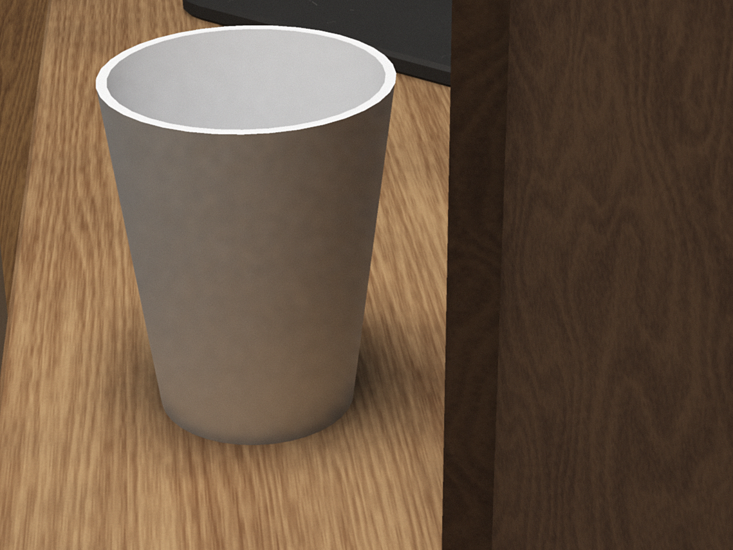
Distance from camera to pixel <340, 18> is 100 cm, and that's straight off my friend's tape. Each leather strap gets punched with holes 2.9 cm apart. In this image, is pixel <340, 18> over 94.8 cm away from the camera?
yep
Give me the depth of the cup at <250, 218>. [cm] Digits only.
58.4
